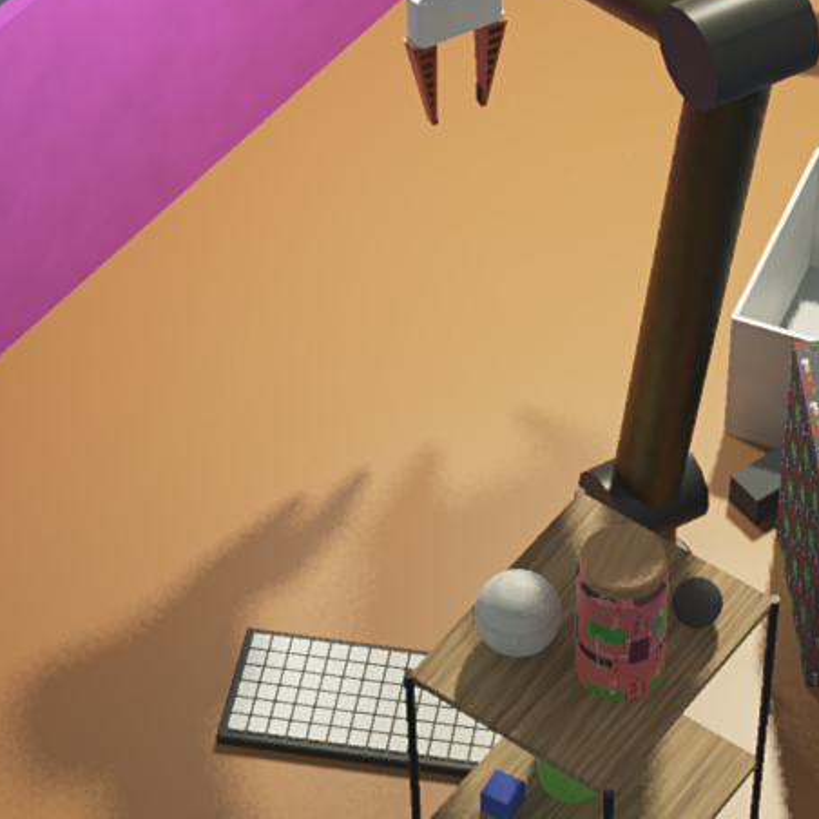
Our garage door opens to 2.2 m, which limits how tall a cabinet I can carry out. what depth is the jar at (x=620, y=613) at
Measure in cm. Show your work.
Physical size ≈ 6.6 cm
Edge pixels: (577, 611), (666, 613)
Apparent size = sqrt((666 - 577)^2 + (613 - 611)^2) = 89 px
Focal length ≈ 3010 px
Depth = focal length * physical size / apparent size = 3010 * 6.6 / 89 = 223.2 cm
